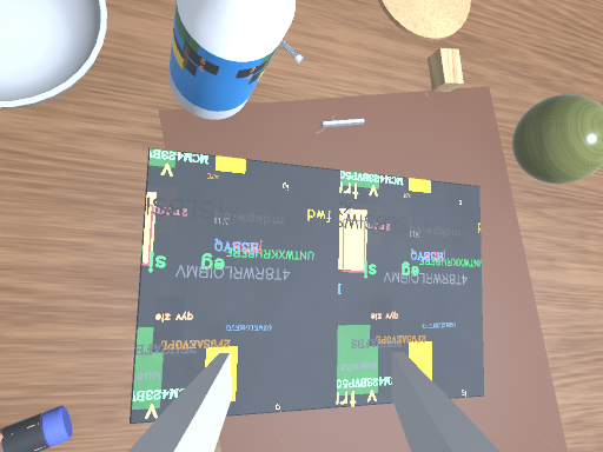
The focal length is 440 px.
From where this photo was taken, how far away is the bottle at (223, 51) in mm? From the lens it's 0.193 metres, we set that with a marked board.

193 millimetres

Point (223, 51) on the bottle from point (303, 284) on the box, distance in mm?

134 millimetres

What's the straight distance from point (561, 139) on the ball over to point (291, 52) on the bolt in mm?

196 millimetres

